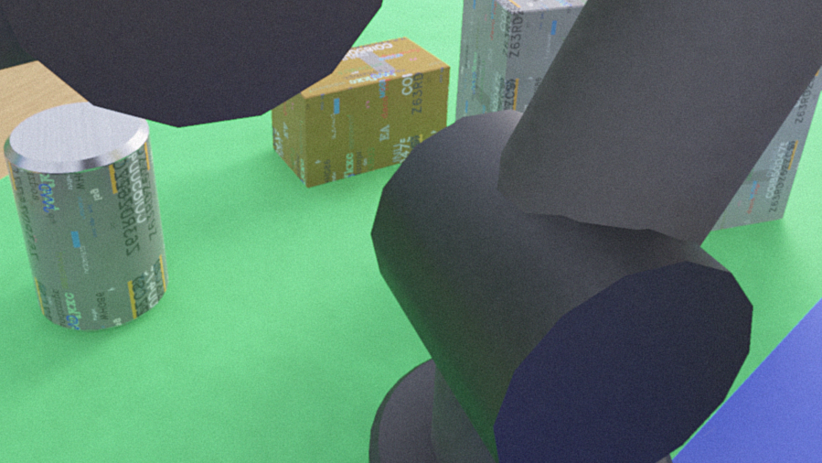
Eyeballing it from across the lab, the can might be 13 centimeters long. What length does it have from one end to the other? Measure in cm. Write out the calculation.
Depth ≈ 45.2 cm
Opposite edges: (71, 103), (101, 330)
Size in the image = √((101 − 71)² + (330 − 103)²) = 229 px
Focal length ≈ 820 px
Actual size = depth × size in the image ÷ focal length = 45.2 × 229 ÷ 820 = 12.6 cm
